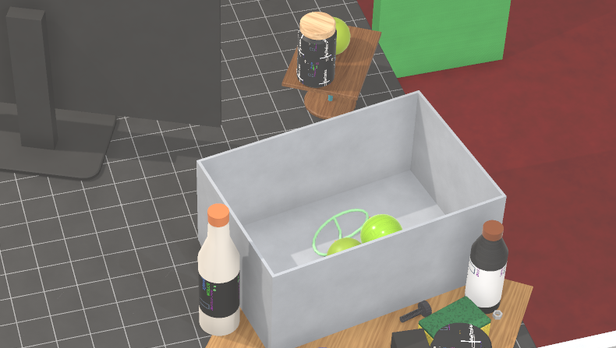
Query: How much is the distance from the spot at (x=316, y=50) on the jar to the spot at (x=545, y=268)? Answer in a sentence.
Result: From the spot at (x=316, y=50) on the jar to the spot at (x=545, y=268) it is 4.5 feet.
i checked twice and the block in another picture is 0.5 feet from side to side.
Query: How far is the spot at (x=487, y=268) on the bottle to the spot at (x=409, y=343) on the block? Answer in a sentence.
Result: As the crow flies, the spot at (x=487, y=268) on the bottle to the spot at (x=409, y=343) on the block is 0.5 feet.
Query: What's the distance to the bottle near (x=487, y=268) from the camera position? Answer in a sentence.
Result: The depth of the bottle near (x=487, y=268) is 7.9 feet.
